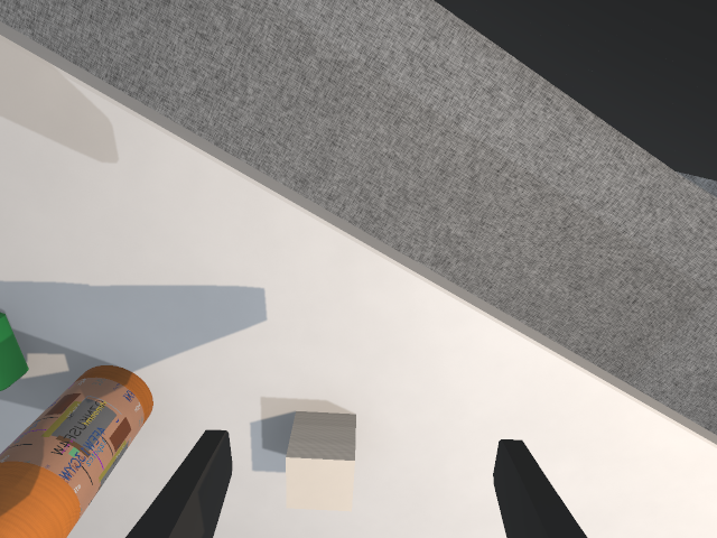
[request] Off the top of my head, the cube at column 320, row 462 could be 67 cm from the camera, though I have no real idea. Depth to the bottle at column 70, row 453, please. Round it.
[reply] 24 cm
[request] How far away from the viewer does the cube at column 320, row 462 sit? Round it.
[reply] 28 cm
